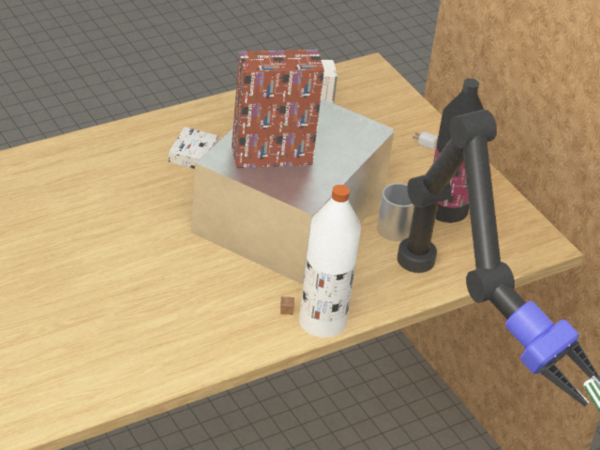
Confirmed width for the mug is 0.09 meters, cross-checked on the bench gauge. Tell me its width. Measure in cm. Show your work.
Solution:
True size = 9.0 cm, as given
Answer: 9.0 cm
